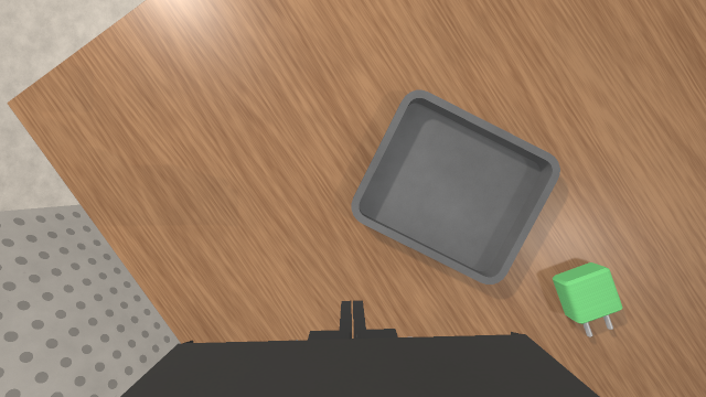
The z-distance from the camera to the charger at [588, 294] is 26 cm.
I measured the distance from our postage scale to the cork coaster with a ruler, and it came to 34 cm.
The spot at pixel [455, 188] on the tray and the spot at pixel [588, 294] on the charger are 14 cm apart.
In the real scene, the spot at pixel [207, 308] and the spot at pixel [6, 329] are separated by 29 cm, point to point.
